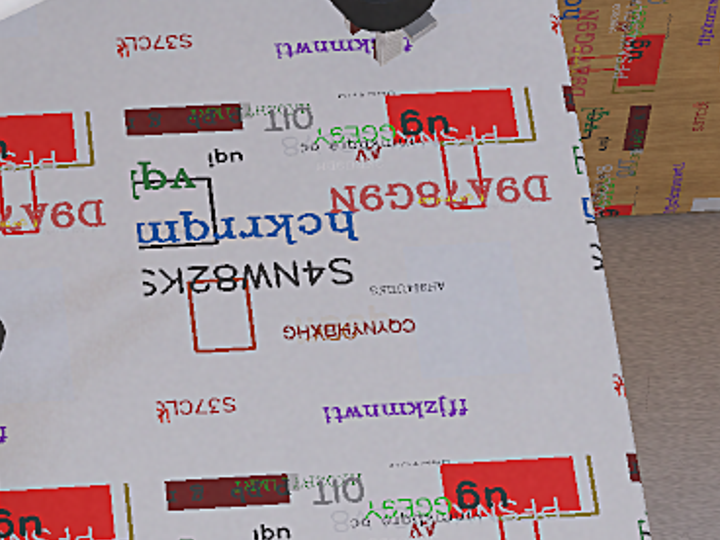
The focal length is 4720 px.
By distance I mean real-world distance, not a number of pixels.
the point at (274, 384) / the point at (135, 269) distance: 0.4 feet
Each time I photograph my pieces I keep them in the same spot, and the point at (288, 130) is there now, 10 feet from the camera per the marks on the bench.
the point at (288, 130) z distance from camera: 10 feet
